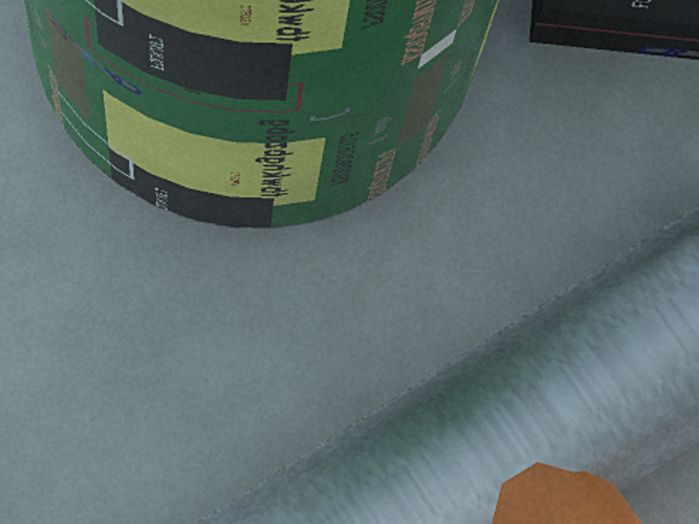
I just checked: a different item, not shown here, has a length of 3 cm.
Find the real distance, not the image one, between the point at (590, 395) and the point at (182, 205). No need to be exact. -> 6 cm.
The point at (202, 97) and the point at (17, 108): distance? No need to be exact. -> 7 cm.
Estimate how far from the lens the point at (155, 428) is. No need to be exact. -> 34 cm.
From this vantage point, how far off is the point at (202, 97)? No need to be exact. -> 29 cm.
